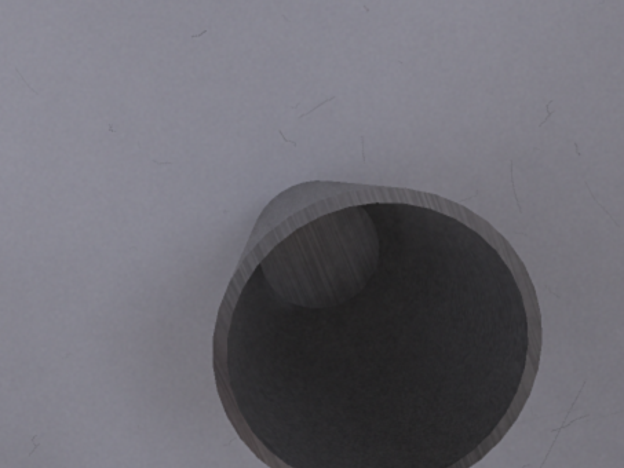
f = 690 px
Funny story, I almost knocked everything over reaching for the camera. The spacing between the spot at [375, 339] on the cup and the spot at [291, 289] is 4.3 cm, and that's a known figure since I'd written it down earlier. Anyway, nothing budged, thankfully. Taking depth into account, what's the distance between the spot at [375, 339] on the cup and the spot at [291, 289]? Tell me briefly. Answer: 4.3 cm
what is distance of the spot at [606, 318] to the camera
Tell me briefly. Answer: Depth: 26.6 cm.
